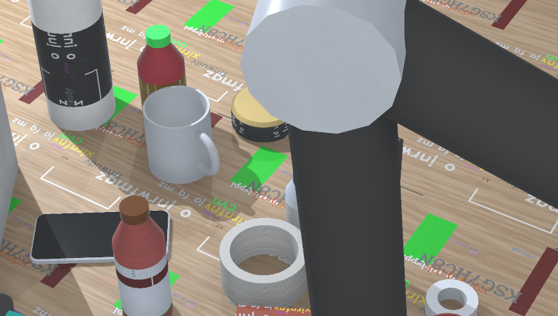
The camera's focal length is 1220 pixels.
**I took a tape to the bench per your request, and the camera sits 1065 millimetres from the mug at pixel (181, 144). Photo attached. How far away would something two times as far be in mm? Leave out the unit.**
2130

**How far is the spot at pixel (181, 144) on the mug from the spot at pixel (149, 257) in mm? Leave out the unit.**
170

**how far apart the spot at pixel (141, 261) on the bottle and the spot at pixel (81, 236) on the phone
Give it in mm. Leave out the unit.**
139

